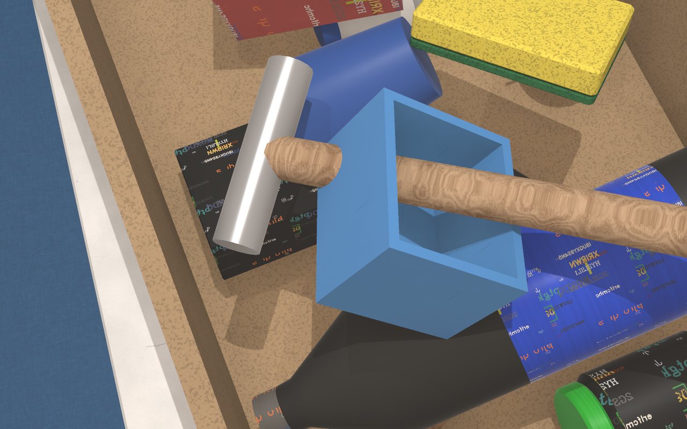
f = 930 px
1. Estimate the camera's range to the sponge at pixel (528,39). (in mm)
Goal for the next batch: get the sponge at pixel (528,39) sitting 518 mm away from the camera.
Approx. 527 mm.
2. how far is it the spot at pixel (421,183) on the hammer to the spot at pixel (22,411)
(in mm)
Approx. 1124 mm.
